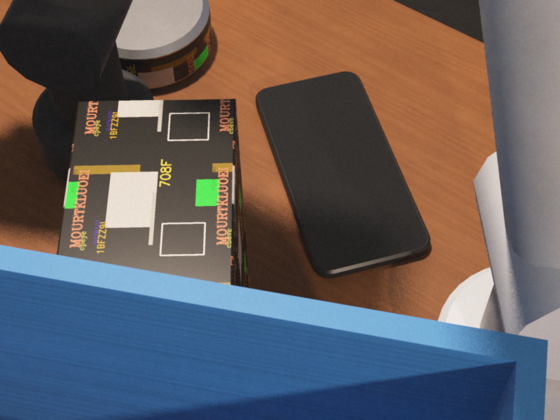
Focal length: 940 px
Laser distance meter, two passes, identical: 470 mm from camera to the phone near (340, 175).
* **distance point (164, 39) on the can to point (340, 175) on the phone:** 118 mm
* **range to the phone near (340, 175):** 470 mm
